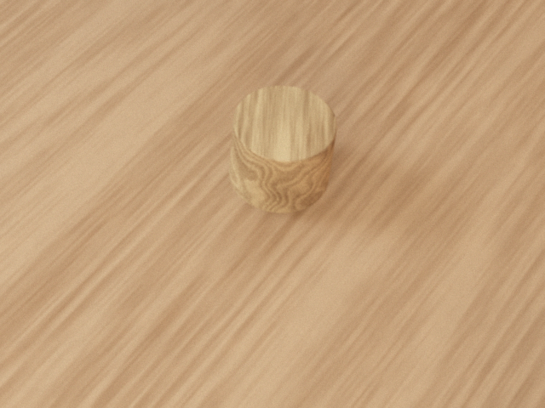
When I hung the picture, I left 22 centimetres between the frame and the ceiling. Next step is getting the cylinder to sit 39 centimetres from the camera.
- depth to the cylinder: 48 centimetres
